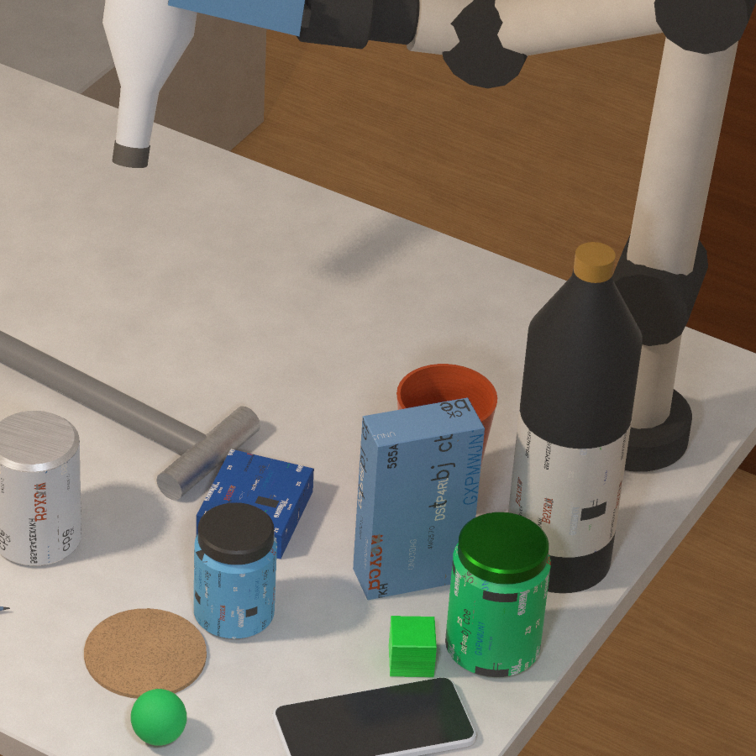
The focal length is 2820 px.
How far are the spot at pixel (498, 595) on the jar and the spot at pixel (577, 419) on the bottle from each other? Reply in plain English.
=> They're about 0.15 metres apart.
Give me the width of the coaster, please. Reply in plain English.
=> About 0.1 metres.
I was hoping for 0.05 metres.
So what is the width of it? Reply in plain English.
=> It measures about 0.1 metres.
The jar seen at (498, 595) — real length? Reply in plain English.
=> Looks like 0.13 metres.
